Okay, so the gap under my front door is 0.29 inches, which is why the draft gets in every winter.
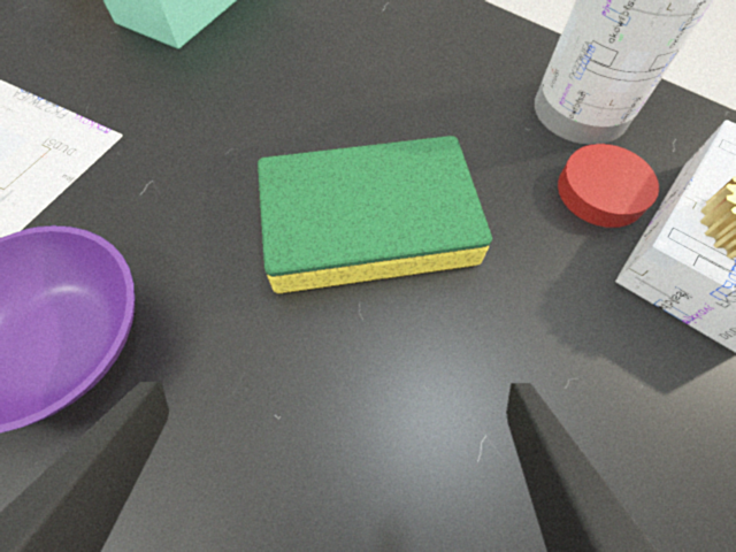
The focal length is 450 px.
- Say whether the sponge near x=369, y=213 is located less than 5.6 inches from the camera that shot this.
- No
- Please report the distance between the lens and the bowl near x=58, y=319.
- 8.7 inches
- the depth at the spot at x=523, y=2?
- 66.2 inches
